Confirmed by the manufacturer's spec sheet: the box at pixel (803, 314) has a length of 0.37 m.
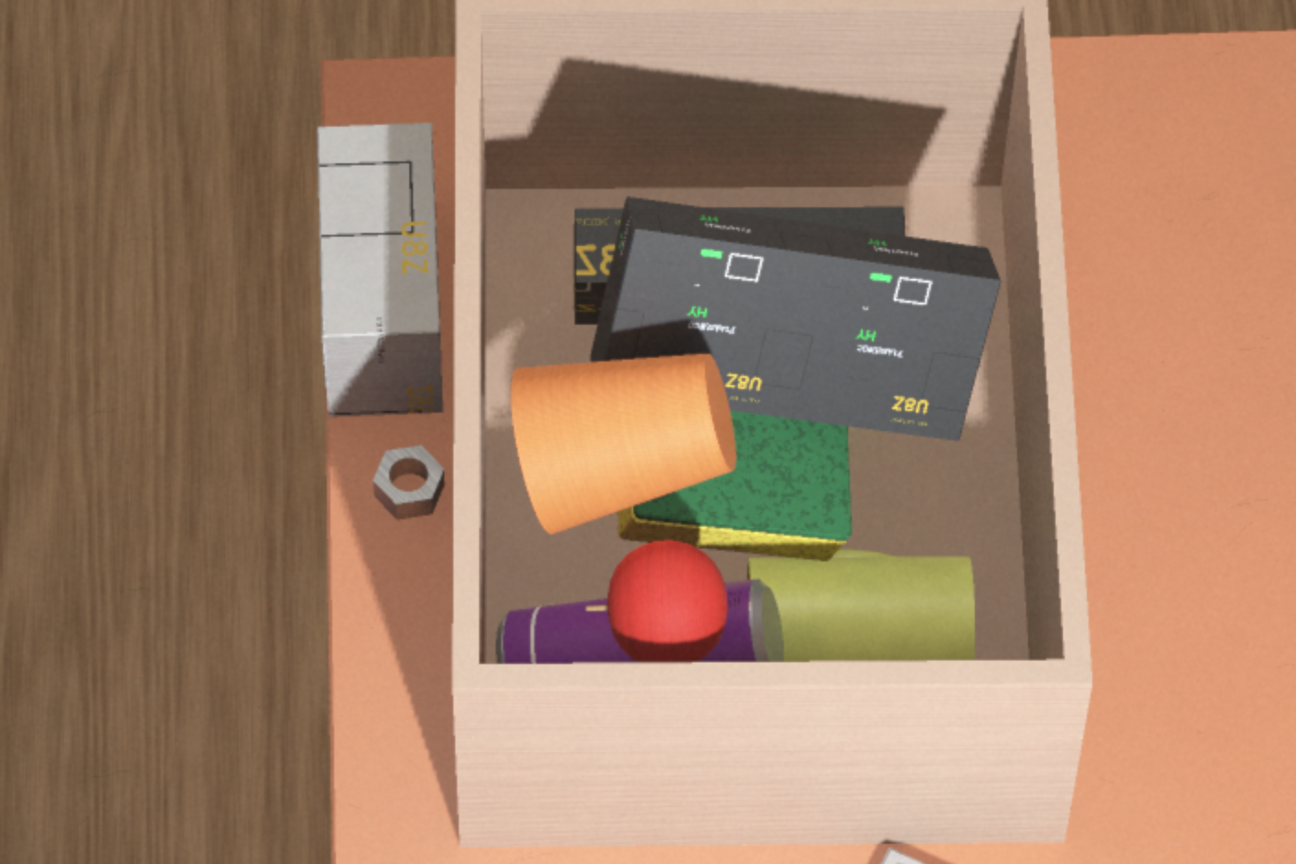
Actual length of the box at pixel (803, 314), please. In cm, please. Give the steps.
Actual size ≈ 37.0 cm (as stated)
So the length is 37.0 cm.
